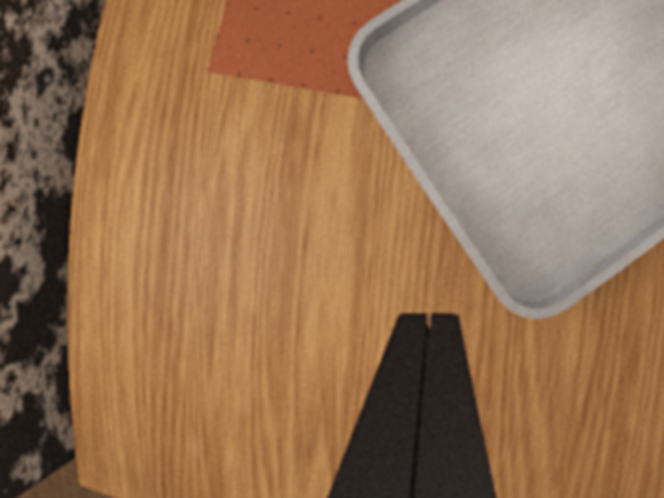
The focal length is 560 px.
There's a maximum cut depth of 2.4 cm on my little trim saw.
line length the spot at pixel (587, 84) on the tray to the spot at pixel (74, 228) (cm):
36.9
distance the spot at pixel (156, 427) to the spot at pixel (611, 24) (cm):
41.8
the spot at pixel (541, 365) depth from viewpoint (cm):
33.2
